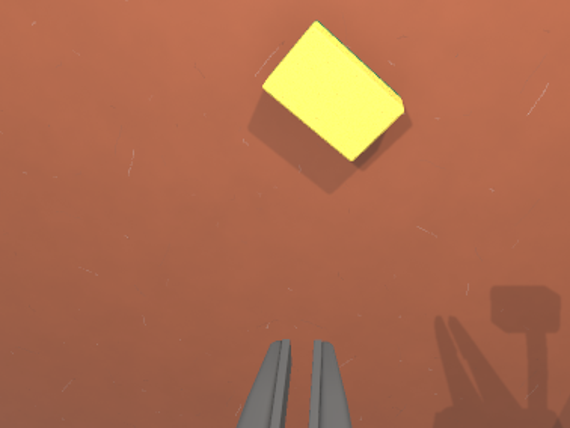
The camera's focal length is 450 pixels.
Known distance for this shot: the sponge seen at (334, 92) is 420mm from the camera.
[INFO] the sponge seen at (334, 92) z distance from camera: 420mm
